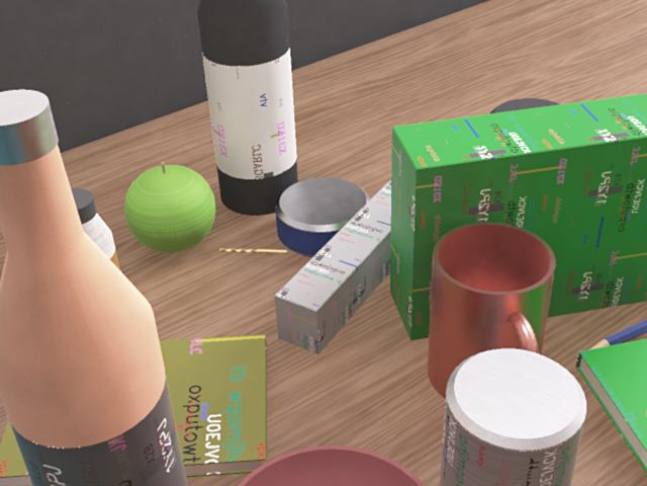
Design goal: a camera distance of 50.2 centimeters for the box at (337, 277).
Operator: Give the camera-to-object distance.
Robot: approximately 64.8 centimeters
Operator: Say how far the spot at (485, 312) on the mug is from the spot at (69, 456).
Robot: approximately 27.1 centimeters
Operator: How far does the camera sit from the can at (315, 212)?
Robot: approximately 73.8 centimeters
